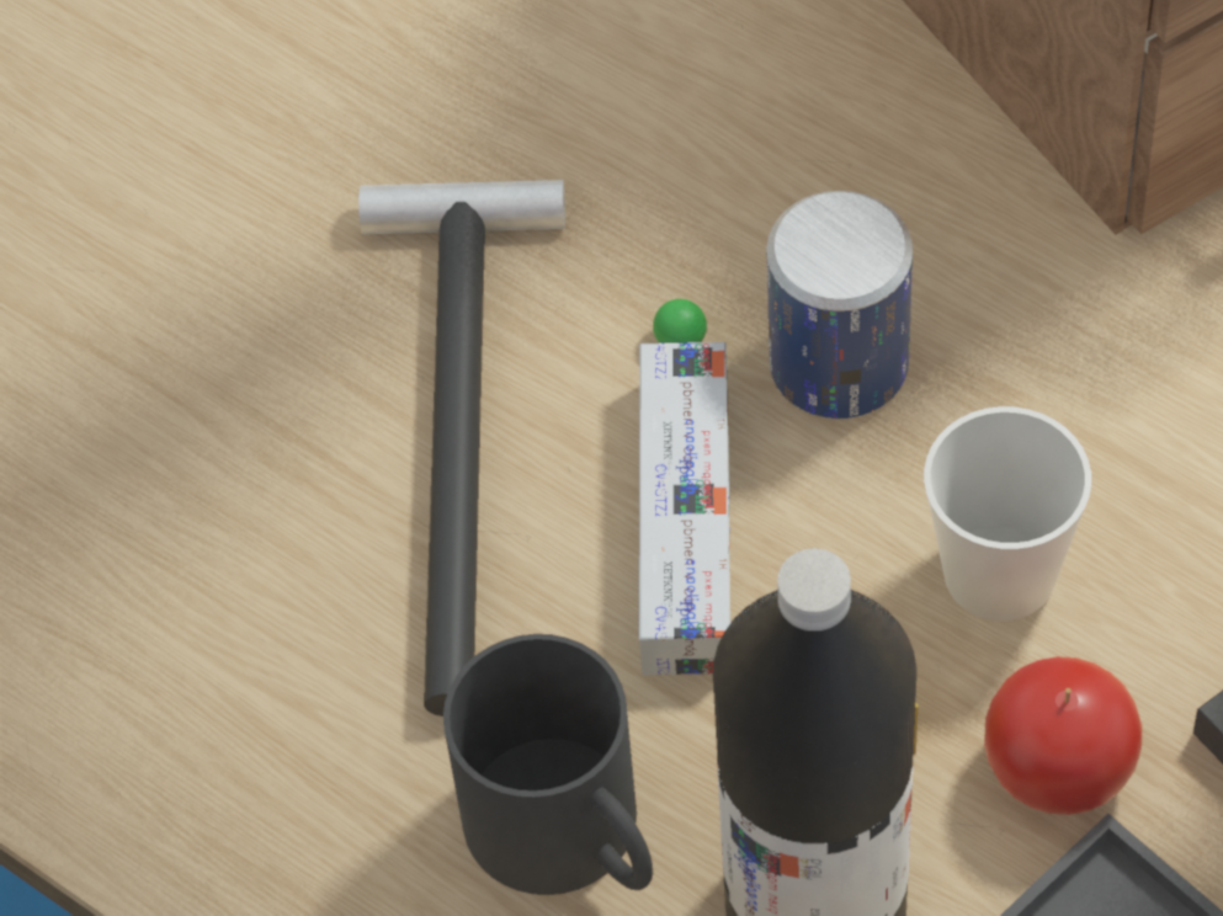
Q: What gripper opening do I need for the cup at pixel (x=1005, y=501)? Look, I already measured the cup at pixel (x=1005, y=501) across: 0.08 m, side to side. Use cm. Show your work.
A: Real span ≈ 8.0 cm (from the question)
No estimate is needed, so the answer is 8.0 cm.
